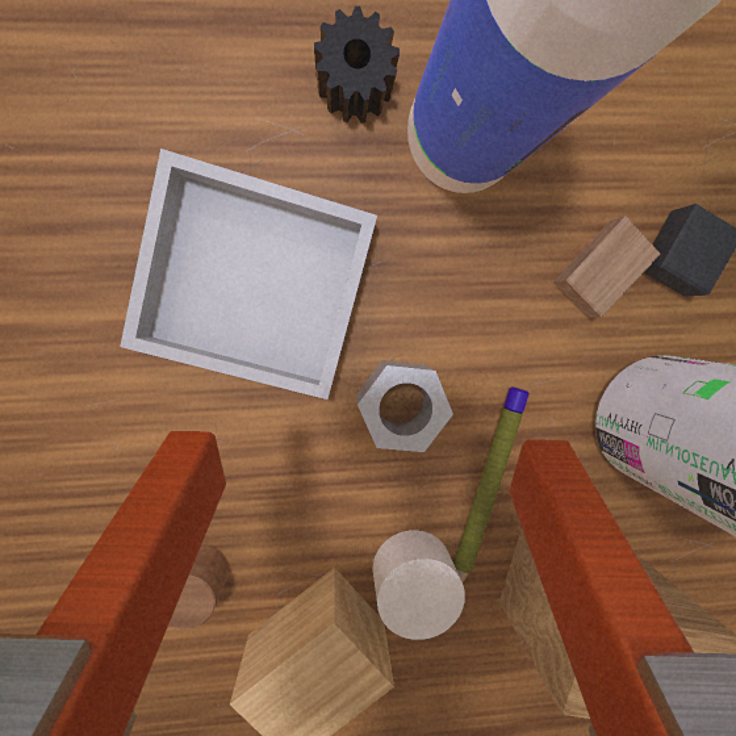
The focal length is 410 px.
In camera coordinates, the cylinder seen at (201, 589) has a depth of 0.185 m.
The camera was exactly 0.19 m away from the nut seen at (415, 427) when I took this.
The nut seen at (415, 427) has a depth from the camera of 0.19 m.
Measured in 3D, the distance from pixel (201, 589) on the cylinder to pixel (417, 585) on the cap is 0.097 m.
